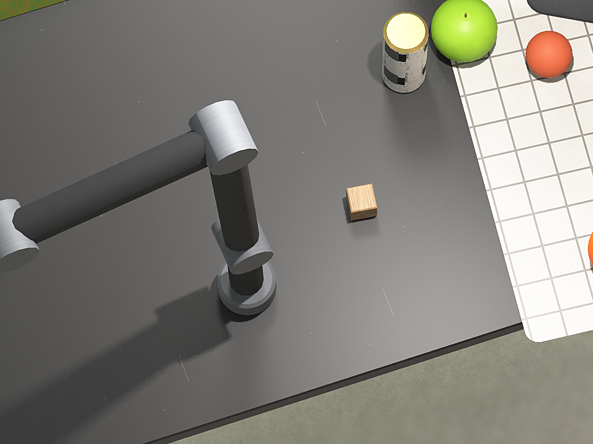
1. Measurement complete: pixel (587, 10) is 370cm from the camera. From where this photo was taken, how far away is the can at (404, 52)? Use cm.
354
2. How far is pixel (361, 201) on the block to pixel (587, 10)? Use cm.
42
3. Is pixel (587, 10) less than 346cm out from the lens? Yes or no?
no
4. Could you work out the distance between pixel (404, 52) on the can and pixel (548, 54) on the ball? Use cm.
22
